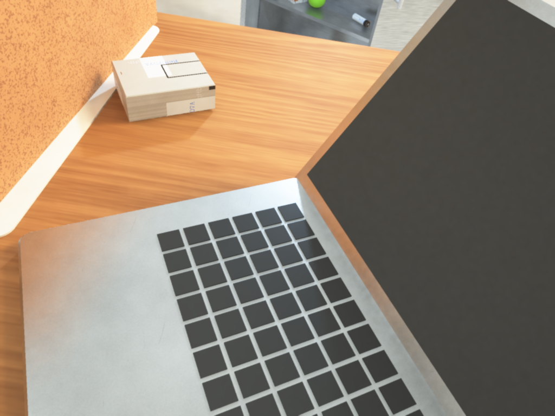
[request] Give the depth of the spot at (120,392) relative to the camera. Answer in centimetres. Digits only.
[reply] 23.7
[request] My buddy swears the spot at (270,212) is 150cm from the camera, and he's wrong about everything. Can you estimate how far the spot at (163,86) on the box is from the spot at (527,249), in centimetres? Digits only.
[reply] 33.2
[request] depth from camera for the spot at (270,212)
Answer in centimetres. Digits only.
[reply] 34.1
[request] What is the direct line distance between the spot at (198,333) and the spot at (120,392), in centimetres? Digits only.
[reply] 5.2
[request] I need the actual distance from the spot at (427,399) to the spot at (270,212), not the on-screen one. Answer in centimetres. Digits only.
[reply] 16.7
